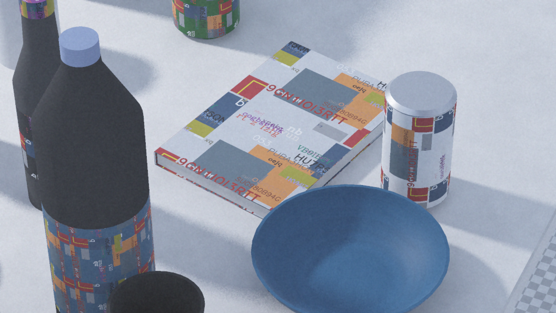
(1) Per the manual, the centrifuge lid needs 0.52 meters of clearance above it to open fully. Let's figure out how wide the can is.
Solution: Roughly 0.07 meters.
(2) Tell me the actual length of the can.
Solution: Probably 0.12 meters.
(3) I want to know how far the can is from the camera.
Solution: Around 1.51 meters.
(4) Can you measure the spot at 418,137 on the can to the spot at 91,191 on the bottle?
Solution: 0.35 meters
